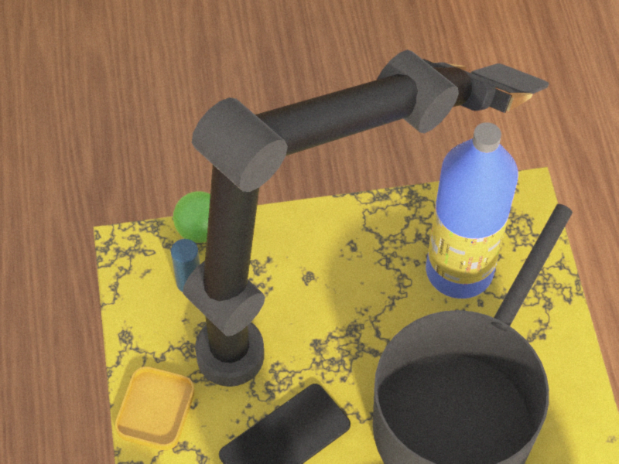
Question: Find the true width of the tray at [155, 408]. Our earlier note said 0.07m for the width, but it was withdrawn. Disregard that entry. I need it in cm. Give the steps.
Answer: Distance ≈ 169.0 cm
Edge pixels: (124, 398), (186, 418)
Size in pixels = sqrt((186 - 124)^2 + (418 - 398)^2) = 65 px
Focal length ≈ 1380 px
Actual size = distance * size in pixels / focal length = 169.0 * 65 / 1380 = 8.0 cm
